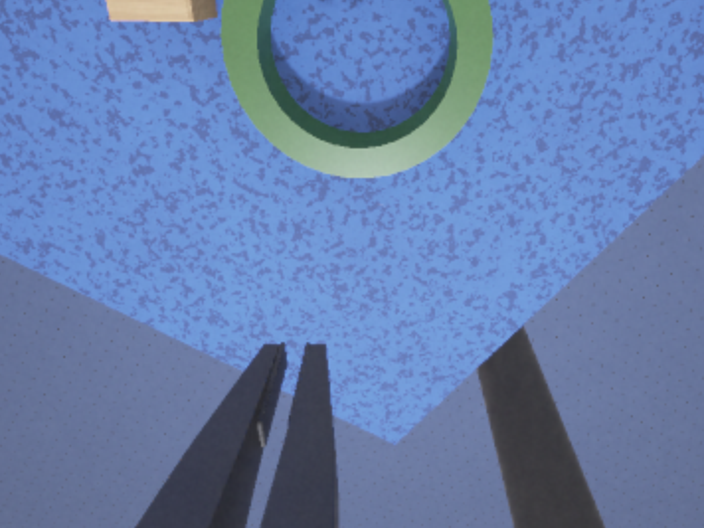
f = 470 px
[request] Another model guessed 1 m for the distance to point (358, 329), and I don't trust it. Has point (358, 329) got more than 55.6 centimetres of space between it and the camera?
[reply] no
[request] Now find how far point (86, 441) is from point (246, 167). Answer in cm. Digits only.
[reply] 172.4
